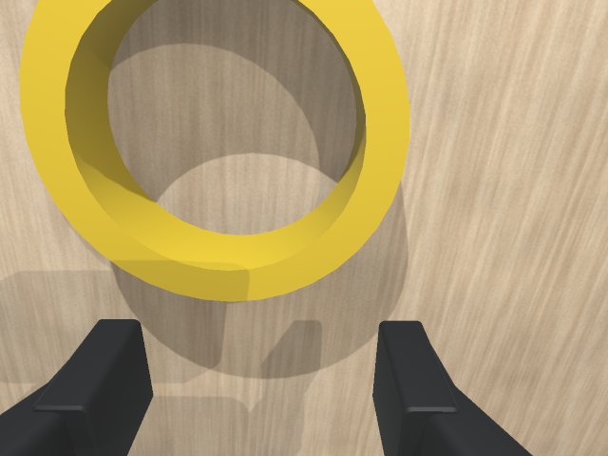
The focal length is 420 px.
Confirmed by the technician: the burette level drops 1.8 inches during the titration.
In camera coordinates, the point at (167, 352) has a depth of 6.5 inches.
